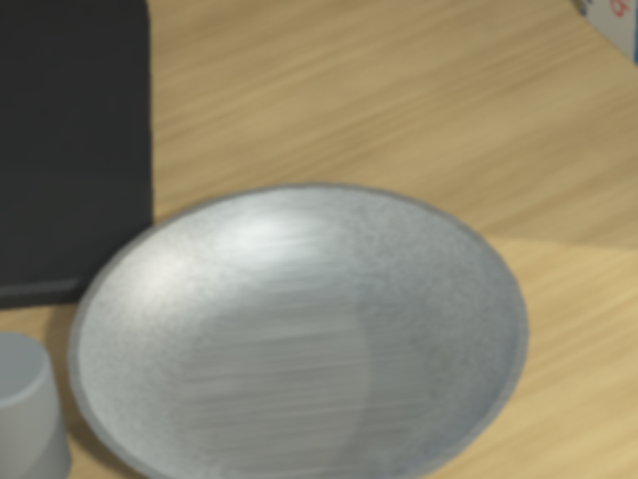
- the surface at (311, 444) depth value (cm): 55.6
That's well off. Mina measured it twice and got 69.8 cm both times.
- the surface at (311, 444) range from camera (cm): 69.8
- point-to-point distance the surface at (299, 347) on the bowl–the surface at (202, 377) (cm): 3.7
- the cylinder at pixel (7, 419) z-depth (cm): 66.2
